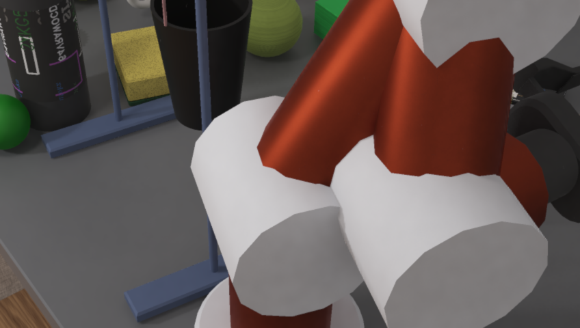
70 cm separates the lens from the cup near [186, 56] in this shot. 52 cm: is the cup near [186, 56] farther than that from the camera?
Yes

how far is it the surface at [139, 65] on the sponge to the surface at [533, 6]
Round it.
About 56 cm

